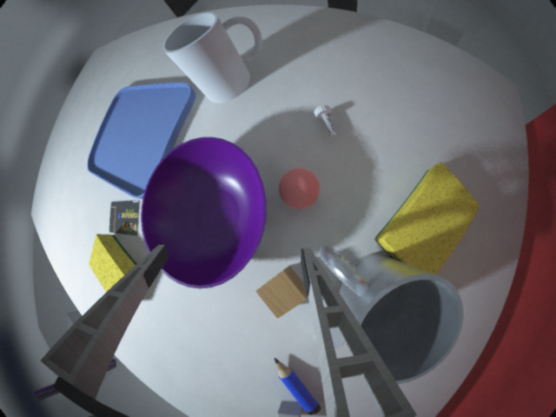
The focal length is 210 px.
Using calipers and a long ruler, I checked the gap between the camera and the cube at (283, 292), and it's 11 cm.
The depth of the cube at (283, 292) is 11 cm.
